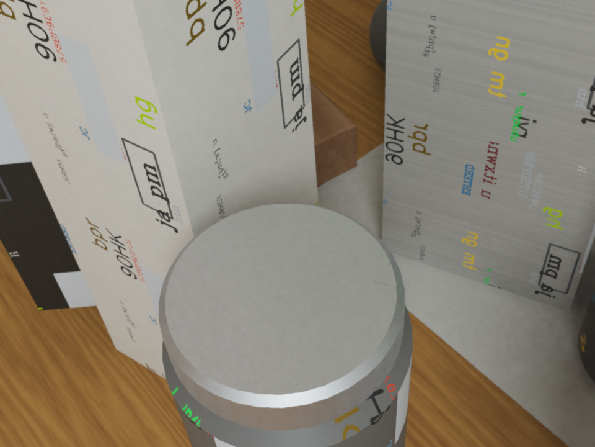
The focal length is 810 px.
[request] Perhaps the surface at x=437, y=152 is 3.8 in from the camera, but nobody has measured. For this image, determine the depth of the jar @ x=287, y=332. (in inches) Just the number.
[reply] 7.3
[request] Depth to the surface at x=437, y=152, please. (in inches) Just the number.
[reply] 12.7
